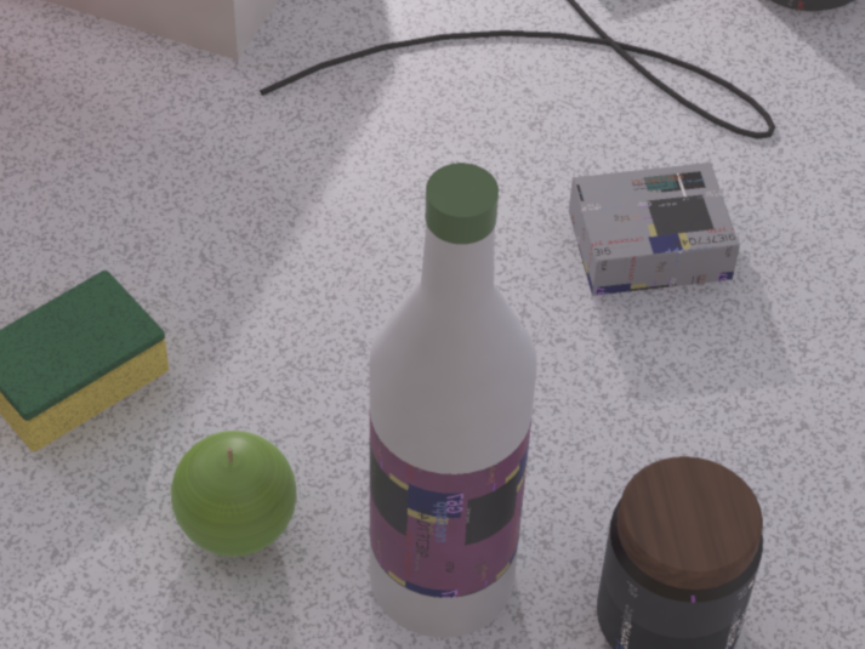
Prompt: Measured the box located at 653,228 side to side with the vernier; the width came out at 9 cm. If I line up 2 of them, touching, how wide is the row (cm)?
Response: 18 centimetres.

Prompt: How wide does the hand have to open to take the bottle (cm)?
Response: About 7.3 centimetres.

